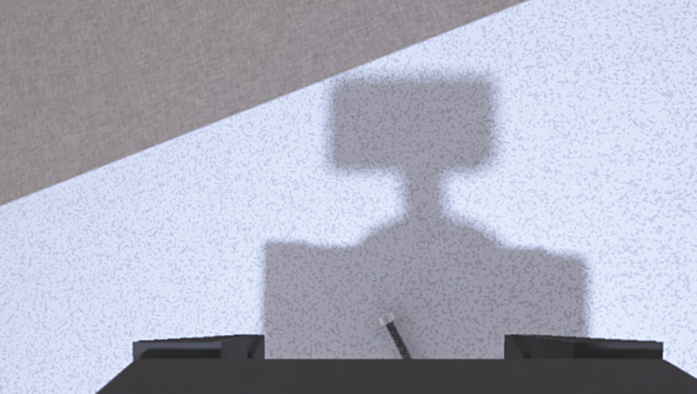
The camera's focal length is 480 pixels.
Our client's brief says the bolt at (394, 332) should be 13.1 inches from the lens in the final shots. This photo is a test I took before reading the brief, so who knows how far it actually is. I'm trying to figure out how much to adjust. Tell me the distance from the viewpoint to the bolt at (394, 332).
10.3 inches

